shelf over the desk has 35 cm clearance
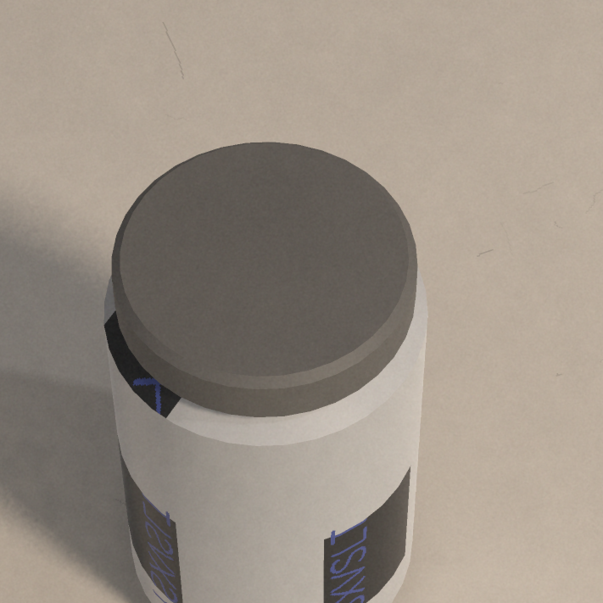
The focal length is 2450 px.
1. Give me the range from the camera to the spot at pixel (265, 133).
Approximately 72 cm
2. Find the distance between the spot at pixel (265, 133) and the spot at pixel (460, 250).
Approximately 7 cm
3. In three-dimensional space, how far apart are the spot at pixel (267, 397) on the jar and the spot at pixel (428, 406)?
Approximately 15 cm
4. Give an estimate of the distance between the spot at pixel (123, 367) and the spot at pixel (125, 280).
Approximately 2 cm
